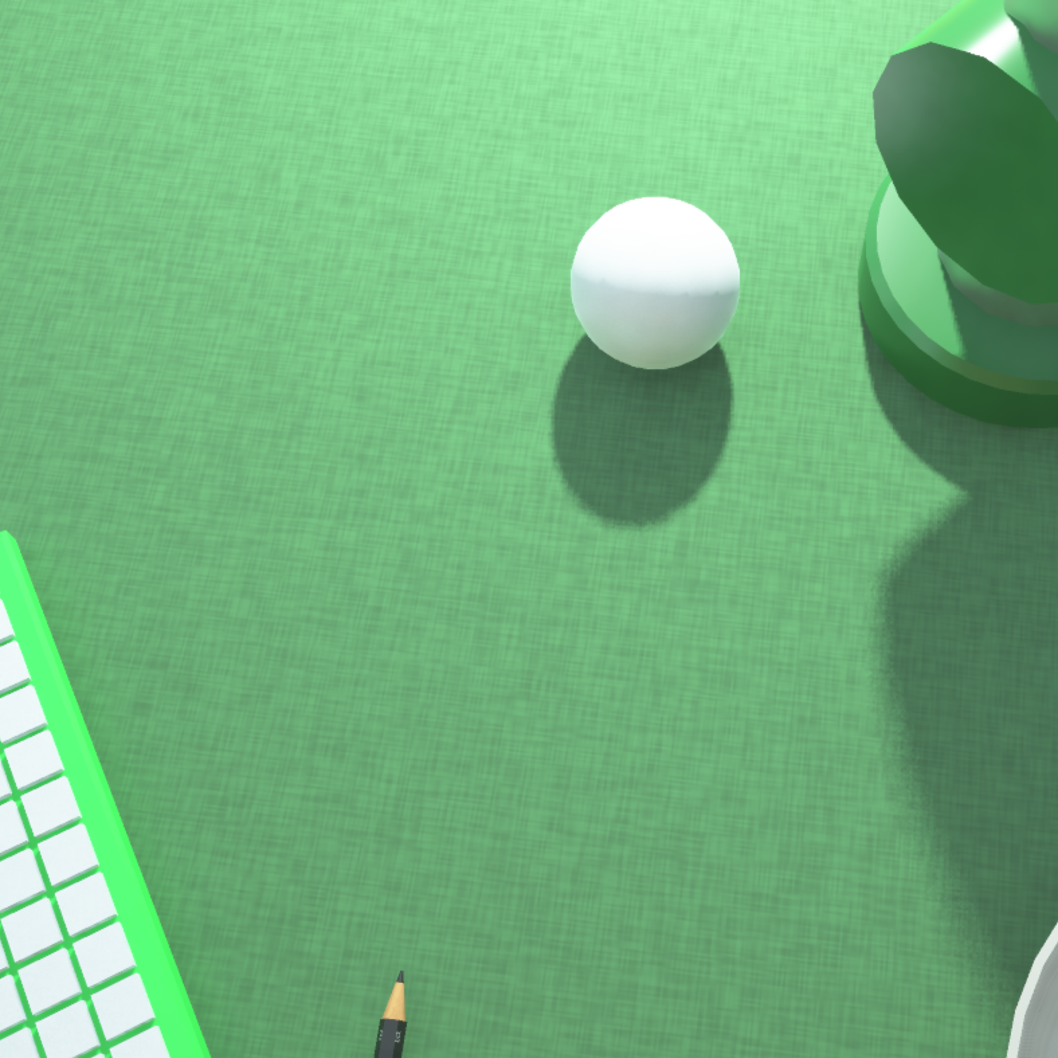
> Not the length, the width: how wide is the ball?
Around 64 millimeters
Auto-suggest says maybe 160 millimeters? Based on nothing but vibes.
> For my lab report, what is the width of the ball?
Around 64 millimeters
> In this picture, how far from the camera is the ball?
Around 582 millimeters
